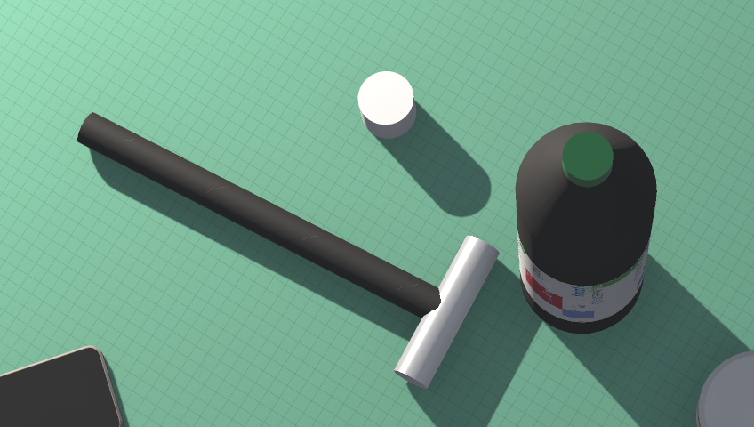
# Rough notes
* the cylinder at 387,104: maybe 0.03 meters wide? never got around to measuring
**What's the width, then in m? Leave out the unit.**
0.04

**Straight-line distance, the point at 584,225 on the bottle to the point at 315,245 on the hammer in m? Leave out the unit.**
0.3

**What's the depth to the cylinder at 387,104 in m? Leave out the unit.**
1.77

